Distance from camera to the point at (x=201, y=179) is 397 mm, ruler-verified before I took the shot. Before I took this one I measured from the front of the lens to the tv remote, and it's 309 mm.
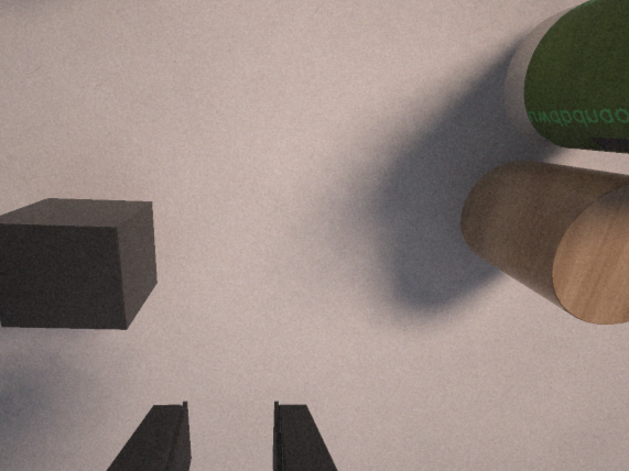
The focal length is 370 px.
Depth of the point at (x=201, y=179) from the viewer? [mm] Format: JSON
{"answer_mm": 397}
